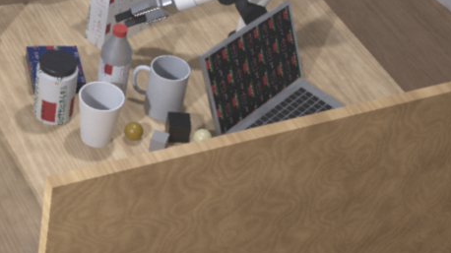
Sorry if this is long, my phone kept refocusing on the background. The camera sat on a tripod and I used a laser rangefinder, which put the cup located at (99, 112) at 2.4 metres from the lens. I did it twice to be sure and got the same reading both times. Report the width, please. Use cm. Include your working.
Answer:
Distance from the camera ≈ 240.0 cm (as stated)
Edges: (80, 114), (119, 114)
Apparent size = 119 - 80 = 39 px
Focal length ≈ 1030 px
True size = distance from the camera × apparent size / focal length = 240.0 × 39 / 1030 = 9.1 cm
